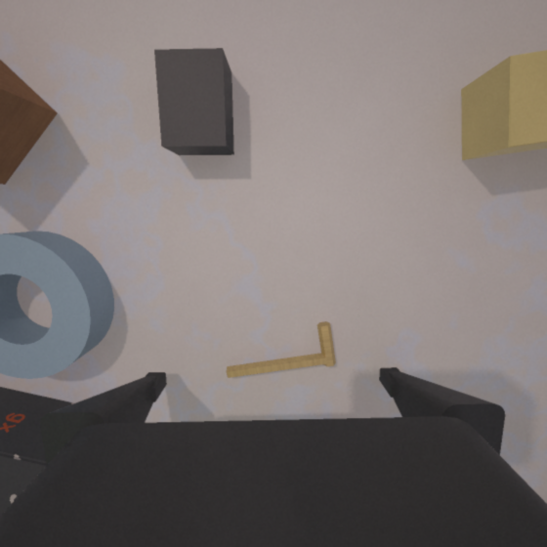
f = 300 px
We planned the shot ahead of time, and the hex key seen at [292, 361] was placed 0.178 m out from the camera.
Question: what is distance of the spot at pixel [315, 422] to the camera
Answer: Along the camera's viewing axis, the spot at pixel [315, 422] is 0.106 m out.

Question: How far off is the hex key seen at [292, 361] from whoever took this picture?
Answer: The depth of the hex key seen at [292, 361] is 0.178 m.

